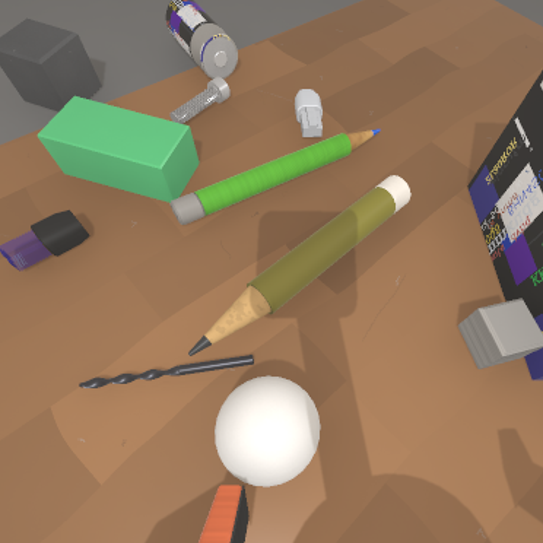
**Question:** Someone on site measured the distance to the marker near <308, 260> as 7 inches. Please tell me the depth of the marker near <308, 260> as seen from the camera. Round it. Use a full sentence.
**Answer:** The distance from the camera to the marker near <308, 260> is 7 inches.

